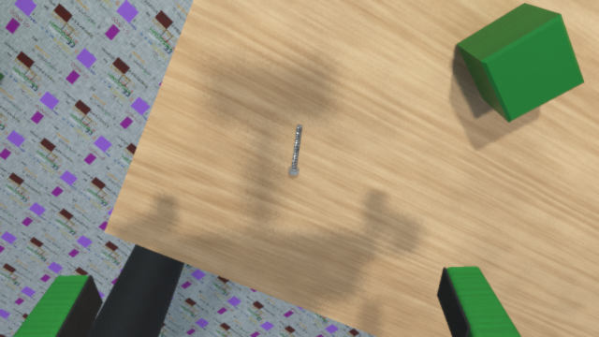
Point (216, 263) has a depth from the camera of 0.249 meters.
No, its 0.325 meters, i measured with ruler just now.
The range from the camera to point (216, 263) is 0.325 meters.
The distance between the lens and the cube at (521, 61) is 0.205 meters.
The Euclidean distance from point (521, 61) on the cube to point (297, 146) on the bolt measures 0.134 meters.
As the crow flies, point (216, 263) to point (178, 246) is 0.033 meters.
